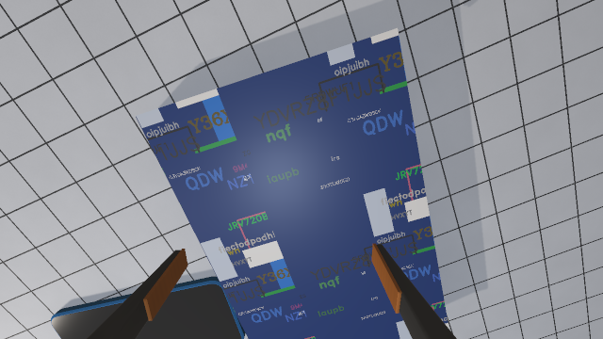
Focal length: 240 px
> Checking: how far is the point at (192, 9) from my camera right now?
Roughly 150 mm.
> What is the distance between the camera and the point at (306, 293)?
Roughly 191 mm.
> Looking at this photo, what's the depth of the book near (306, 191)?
Roughly 166 mm.
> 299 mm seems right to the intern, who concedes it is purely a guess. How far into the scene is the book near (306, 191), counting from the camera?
Roughly 166 mm.
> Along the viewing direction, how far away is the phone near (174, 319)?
Roughly 208 mm.
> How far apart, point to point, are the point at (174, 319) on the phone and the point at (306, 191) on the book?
Roughly 169 mm.
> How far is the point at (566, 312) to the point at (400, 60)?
Roughly 301 mm.
